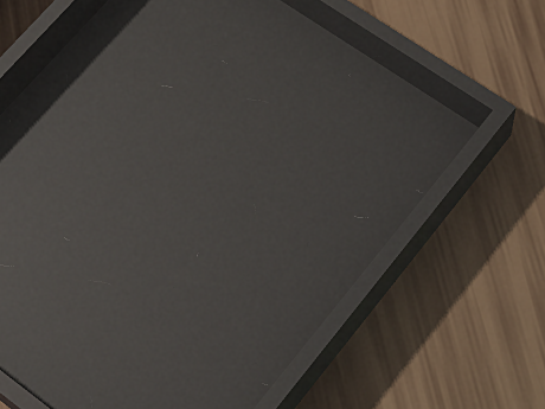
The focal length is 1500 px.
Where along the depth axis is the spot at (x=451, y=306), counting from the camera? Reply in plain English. The camera sees the spot at (x=451, y=306) at a depth of 53.1 cm.
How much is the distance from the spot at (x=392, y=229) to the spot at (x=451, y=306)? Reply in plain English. The Euclidean distance from the spot at (x=392, y=229) to the spot at (x=451, y=306) measures 3.5 cm.
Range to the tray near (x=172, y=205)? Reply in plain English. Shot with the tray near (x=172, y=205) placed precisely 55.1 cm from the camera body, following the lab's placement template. Seen from the camera, the tray near (x=172, y=205) lies at a depth of 55.1 cm.
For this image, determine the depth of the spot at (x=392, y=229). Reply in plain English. Along the camera's viewing axis, the spot at (x=392, y=229) is 54.2 cm out.
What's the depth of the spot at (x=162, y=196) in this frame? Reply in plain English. The spot at (x=162, y=196) sits 55.3 cm from the camera.
